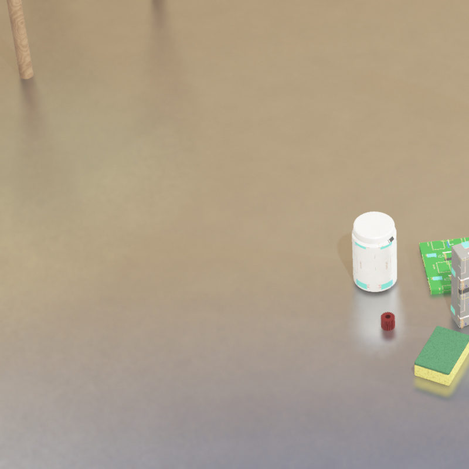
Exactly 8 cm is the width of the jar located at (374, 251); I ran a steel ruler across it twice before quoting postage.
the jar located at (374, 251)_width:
8 cm
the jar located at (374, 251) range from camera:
360 cm
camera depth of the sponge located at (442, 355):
350 cm
